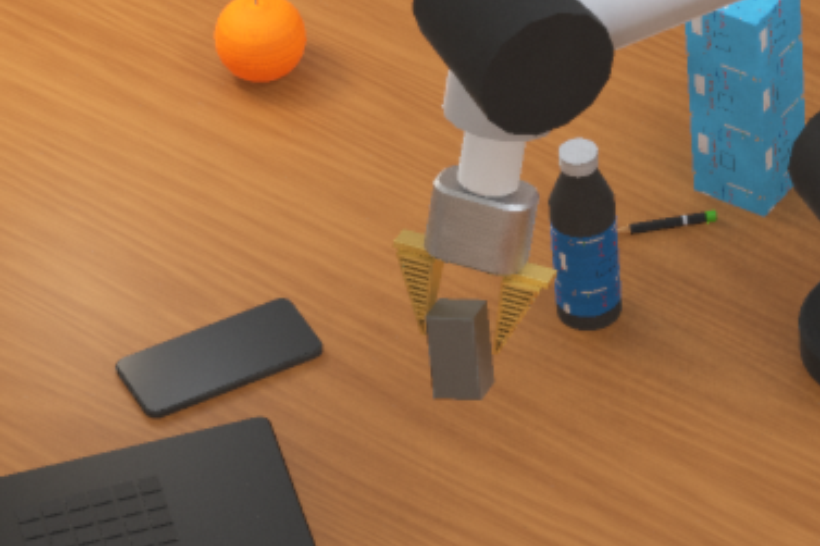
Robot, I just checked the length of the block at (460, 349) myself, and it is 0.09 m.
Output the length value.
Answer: 0.09 m
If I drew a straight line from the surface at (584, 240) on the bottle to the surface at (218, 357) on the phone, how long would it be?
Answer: 0.37 m
